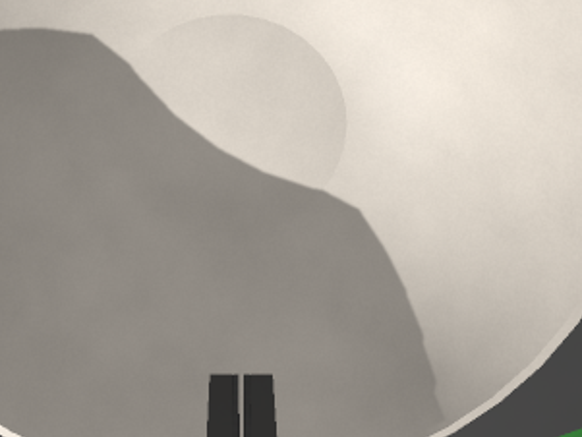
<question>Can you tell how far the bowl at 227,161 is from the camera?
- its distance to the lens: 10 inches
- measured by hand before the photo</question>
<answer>10 inches</answer>
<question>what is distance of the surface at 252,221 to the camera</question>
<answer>Roughly 10.6 inches</answer>
